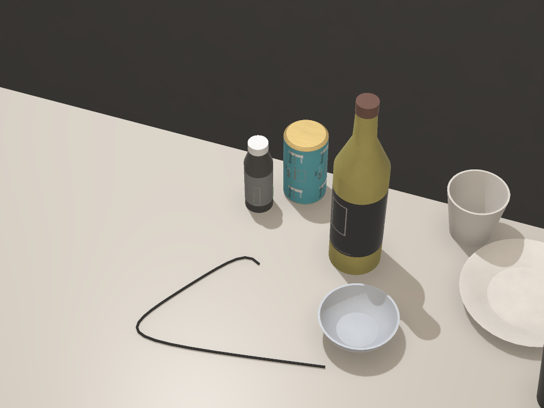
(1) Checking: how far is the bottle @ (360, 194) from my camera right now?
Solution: ~1.4 meters
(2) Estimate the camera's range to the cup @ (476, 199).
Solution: ~1.5 meters
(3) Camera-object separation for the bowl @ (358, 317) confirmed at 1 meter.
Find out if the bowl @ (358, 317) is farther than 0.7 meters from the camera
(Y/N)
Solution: Y
